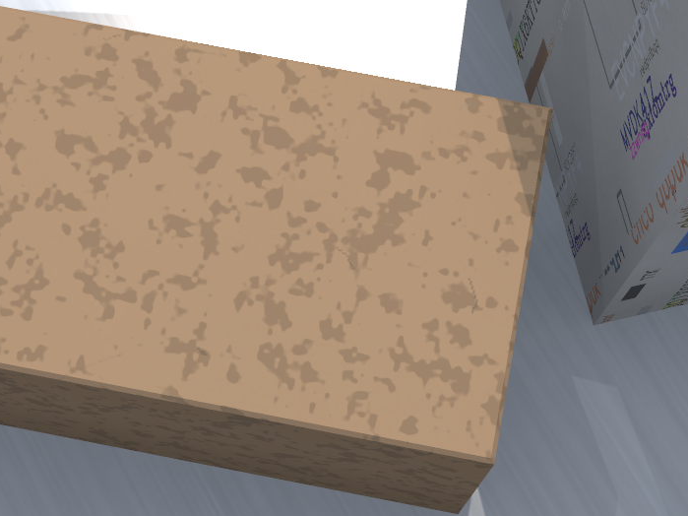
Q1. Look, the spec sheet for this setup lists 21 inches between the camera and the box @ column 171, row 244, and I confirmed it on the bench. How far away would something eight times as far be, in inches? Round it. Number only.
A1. 168

